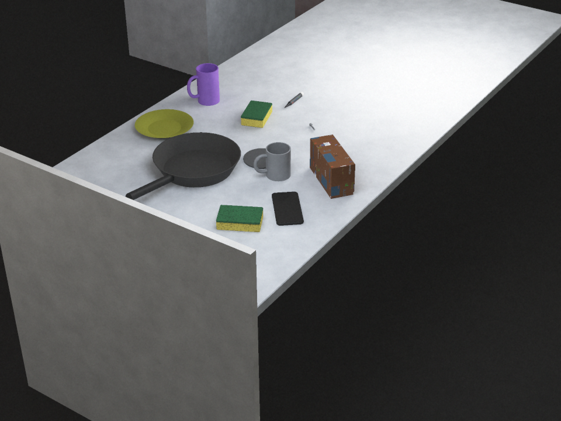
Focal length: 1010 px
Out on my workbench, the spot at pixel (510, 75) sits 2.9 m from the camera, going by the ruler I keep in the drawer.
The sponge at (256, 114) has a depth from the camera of 2.65 m.
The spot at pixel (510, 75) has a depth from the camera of 2.9 m.
